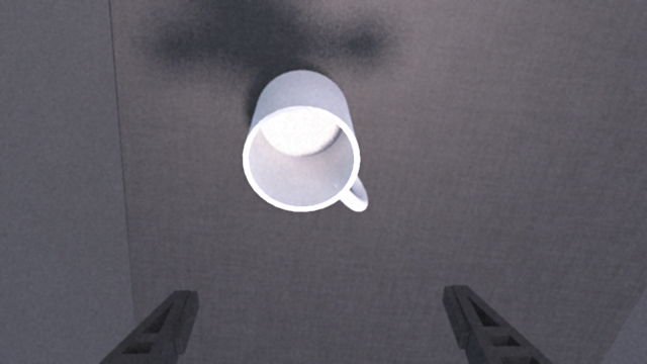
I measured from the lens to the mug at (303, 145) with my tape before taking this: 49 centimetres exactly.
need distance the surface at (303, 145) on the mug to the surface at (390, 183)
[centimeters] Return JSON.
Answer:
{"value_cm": 11.1}
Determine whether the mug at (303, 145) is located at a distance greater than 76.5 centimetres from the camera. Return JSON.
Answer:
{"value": false}
